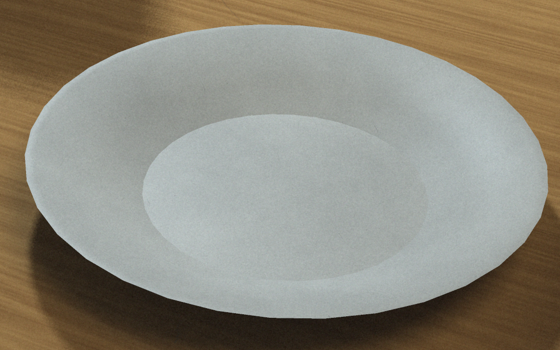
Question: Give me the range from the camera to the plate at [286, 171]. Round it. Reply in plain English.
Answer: Estimated at 43 centimeters.

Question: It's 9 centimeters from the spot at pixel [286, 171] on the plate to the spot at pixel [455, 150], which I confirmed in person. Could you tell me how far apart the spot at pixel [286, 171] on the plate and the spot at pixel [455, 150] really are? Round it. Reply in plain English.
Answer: It comes to 9 centimeters.

